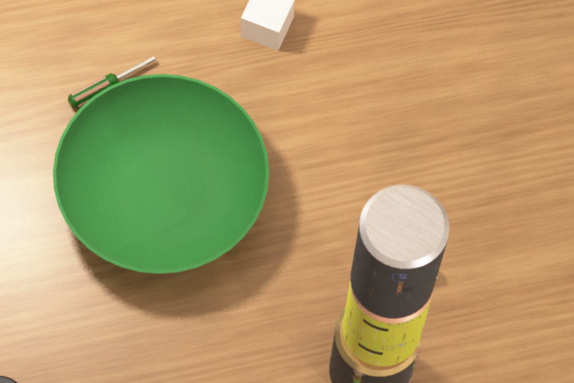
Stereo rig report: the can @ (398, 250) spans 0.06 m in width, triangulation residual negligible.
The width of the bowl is 0.18 m.
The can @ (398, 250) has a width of 0.06 m.
